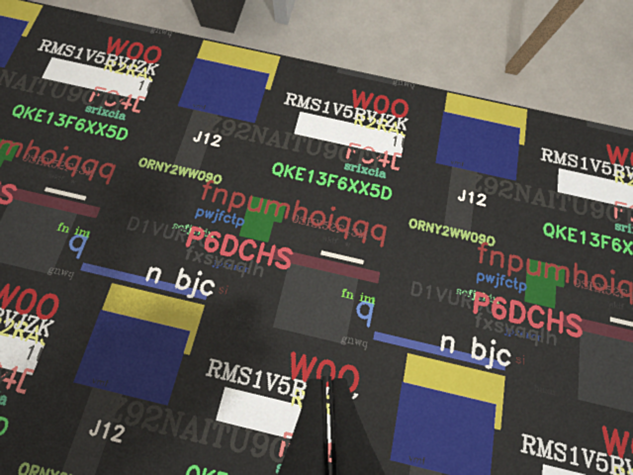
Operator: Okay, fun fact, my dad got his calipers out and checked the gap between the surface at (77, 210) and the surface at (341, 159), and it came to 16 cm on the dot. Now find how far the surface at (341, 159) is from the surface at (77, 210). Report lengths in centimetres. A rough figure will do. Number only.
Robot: 16
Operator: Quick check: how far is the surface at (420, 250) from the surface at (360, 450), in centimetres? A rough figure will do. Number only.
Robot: 13
